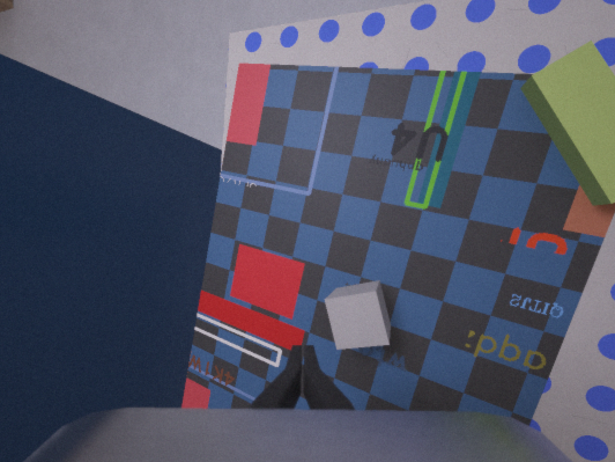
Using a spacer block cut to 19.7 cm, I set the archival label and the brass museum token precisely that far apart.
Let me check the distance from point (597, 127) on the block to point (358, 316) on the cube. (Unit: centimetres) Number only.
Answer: 17.7
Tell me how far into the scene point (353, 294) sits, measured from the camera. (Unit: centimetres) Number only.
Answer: 17.9
